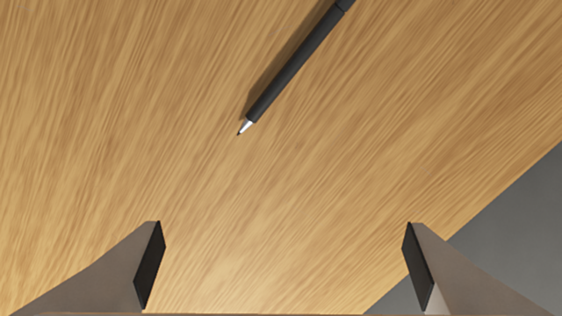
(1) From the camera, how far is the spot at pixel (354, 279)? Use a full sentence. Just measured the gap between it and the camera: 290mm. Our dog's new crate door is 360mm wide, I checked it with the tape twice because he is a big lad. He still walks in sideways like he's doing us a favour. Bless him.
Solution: The spot at pixel (354, 279) has a depth from the camera of 290mm.
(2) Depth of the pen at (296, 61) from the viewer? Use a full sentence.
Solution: The depth of the pen at (296, 61) is 191mm.
